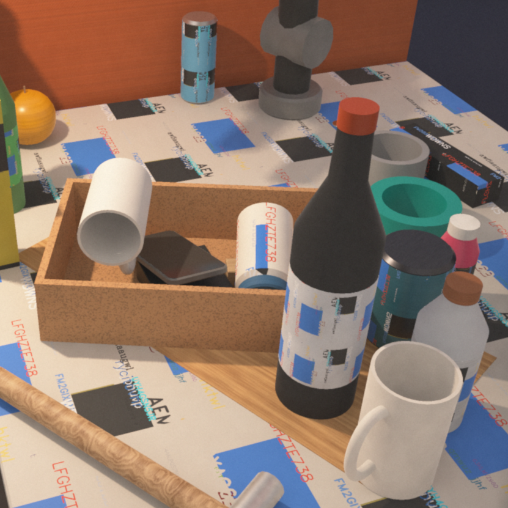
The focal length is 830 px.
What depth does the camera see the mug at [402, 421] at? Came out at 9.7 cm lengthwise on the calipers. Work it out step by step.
Actual span = 9.7 cm (given)
Edge pixels: (381, 495), (424, 344)
Span in the image = √((424 − 381)² + (495 − 344)²) = 157 px
Distance = focal length × actual span ÷ span in the image = 830 × 9.7 ÷ 157 = 51.3 cm
